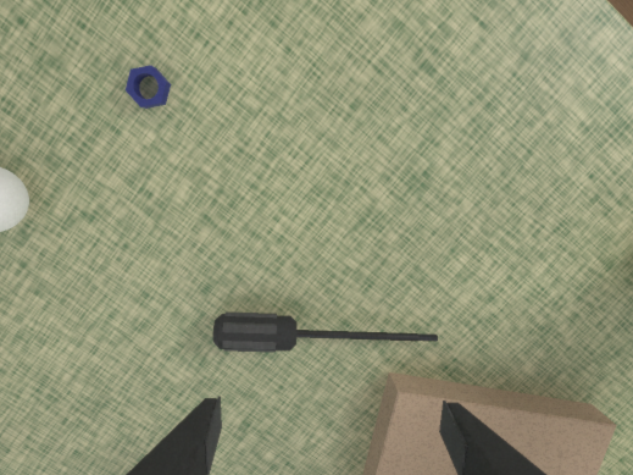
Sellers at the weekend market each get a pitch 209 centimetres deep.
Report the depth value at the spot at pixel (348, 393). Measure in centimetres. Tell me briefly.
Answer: Maybe 24 centimetres.
